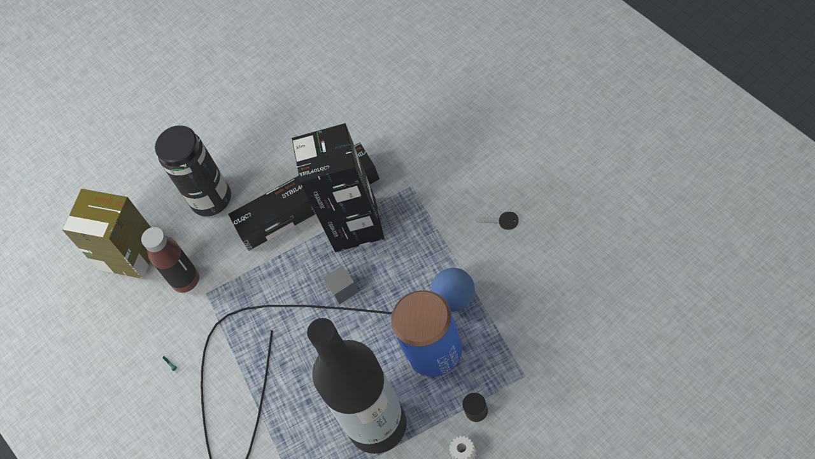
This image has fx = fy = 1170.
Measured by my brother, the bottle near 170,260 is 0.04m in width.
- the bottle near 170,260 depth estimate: 1.52m
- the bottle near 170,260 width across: 0.04m
